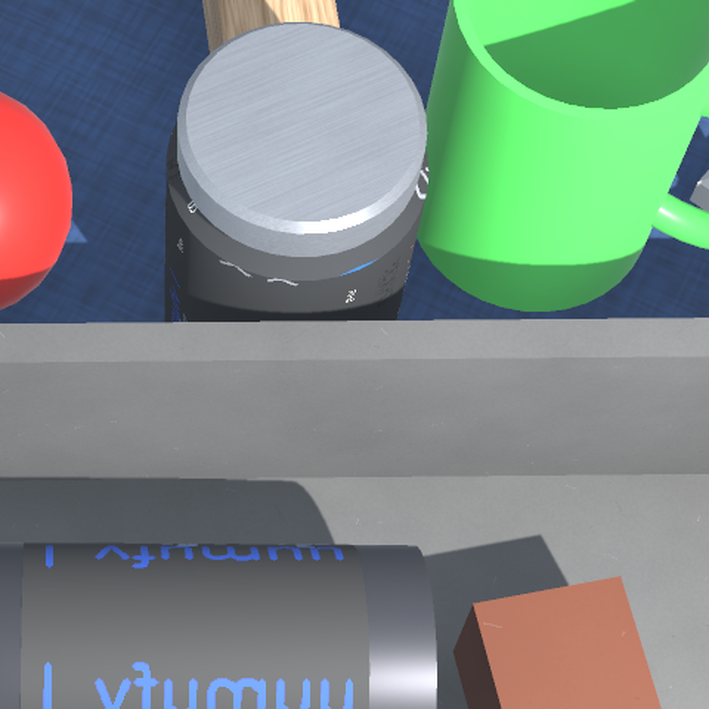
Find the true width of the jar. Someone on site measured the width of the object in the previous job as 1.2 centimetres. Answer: 6.2 centimetres
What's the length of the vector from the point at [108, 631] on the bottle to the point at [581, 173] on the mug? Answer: 16.6 centimetres
